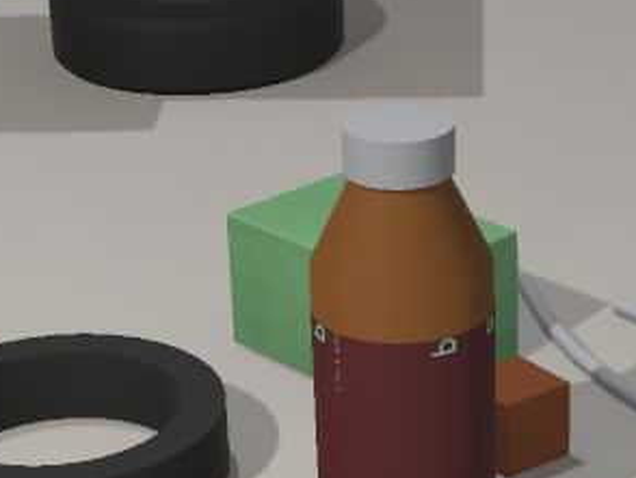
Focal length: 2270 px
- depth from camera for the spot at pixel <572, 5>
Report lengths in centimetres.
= 113
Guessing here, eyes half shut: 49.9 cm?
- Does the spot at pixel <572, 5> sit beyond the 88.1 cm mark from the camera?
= Yes
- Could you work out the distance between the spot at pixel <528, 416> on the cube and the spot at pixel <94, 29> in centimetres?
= 40.5
